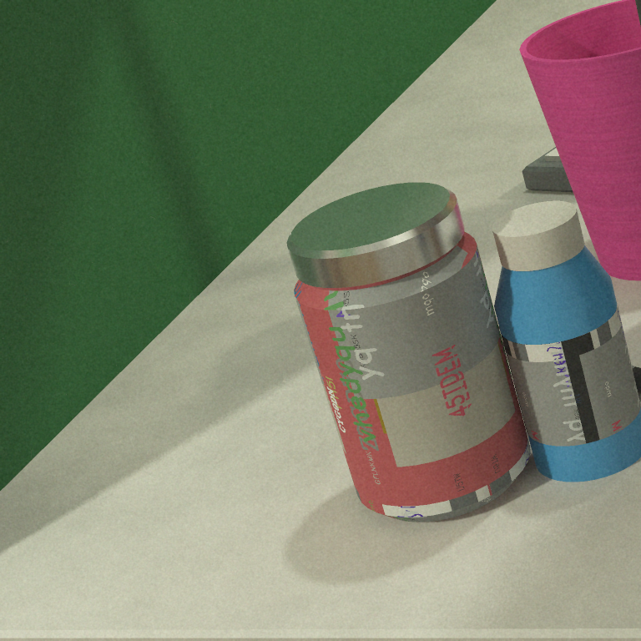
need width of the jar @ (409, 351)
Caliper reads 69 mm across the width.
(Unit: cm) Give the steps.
Physical size ≈ 6.9 cm (your figure)
So the width is 6.9 cm.
